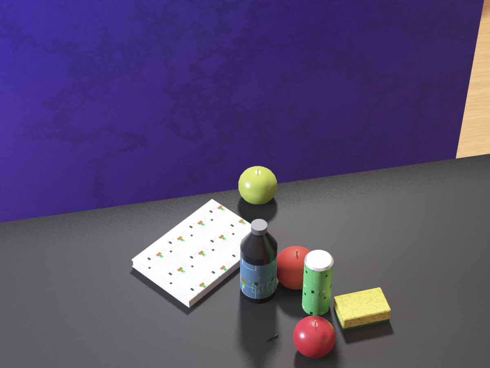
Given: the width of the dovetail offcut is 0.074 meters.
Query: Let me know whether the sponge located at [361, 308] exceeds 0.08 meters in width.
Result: no
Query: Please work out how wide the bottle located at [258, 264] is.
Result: 0.07 meters
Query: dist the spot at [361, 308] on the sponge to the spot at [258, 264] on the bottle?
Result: 0.21 meters
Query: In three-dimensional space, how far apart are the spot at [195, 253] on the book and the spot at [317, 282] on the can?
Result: 0.28 meters
